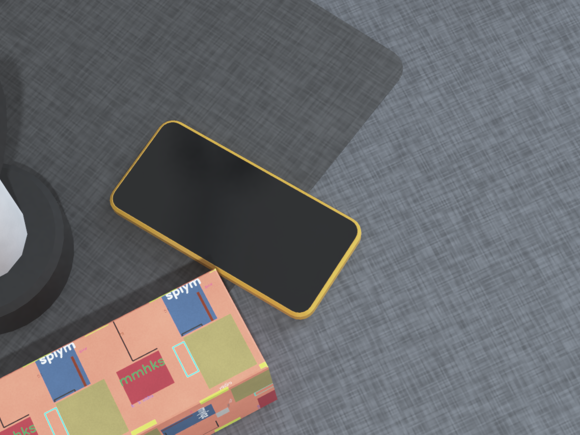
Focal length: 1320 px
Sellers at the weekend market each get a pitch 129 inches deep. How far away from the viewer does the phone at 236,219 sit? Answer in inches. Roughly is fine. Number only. 30
